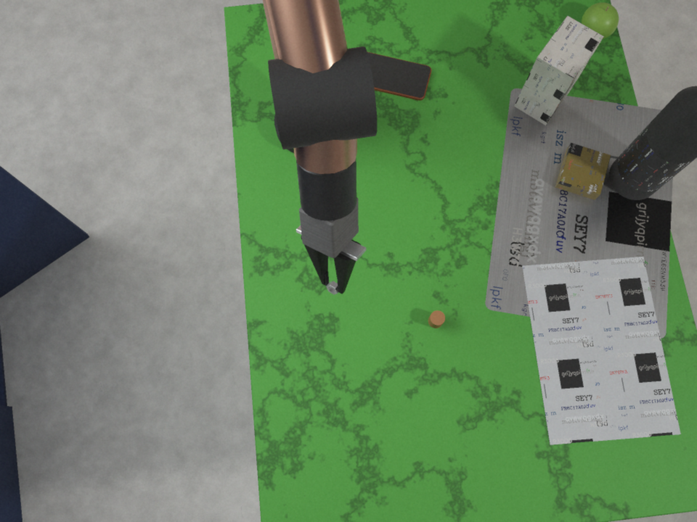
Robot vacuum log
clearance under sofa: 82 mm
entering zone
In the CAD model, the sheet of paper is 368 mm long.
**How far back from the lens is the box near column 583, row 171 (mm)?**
approx. 1404 mm

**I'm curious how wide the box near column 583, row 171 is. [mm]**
approx. 93 mm

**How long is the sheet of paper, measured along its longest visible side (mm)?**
368 mm

